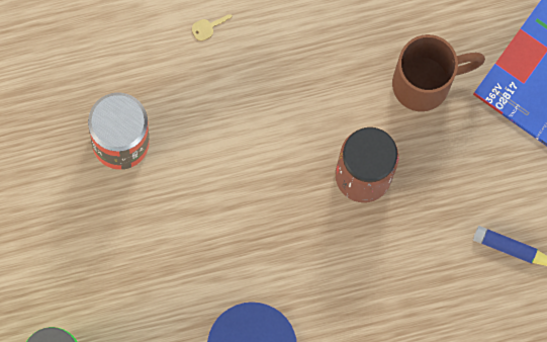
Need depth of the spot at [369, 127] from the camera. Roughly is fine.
roughly 11 feet
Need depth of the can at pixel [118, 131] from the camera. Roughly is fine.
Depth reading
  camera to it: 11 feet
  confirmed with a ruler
11 feet
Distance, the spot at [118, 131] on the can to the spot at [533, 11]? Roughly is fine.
roughly 2 feet
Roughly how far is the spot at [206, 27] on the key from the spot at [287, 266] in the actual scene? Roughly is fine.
roughly 1 foot
